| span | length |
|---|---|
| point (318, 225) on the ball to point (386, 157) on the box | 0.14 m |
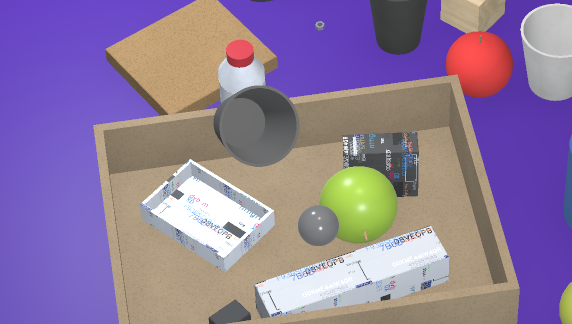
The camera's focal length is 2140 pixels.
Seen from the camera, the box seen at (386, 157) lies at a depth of 2.57 m.
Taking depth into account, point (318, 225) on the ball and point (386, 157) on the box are 0.14 m apart.
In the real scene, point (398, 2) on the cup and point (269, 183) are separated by 0.28 m, point to point.
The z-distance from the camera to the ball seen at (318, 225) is 2.49 m.
